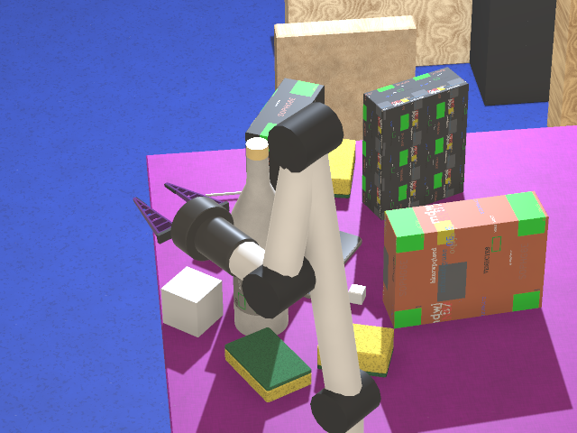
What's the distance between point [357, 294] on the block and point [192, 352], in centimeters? 25
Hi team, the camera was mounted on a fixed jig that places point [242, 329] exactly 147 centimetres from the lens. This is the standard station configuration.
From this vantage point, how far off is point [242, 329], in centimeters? 147
